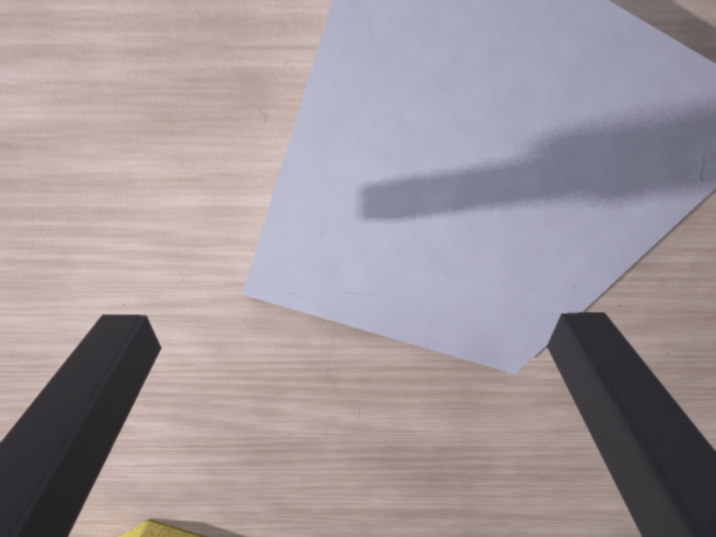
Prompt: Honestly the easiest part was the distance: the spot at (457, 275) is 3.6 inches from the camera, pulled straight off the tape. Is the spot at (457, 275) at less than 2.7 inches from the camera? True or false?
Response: false

